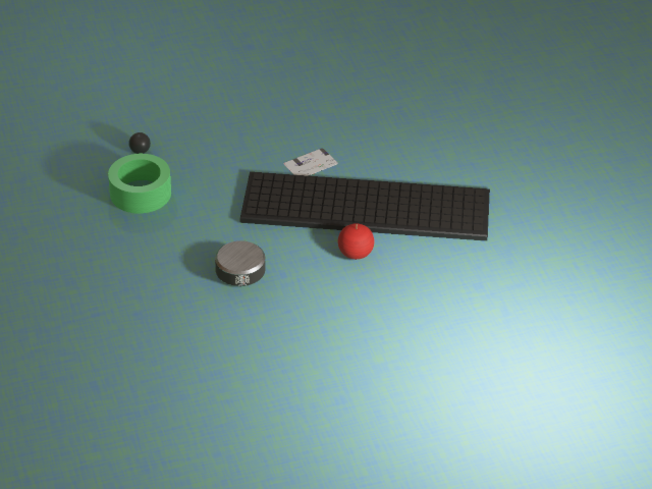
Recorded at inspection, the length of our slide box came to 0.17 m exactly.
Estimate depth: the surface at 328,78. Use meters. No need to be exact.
3.4
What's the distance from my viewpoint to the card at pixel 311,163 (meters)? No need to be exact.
3.2
